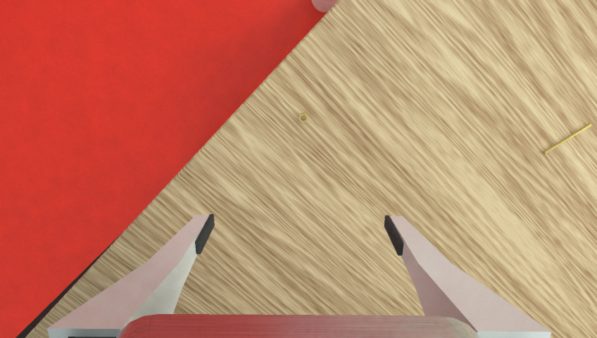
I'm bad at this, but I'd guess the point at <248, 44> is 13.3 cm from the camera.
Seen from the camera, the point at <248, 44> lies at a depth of 123.7 cm.
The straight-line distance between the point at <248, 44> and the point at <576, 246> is 105.8 cm.
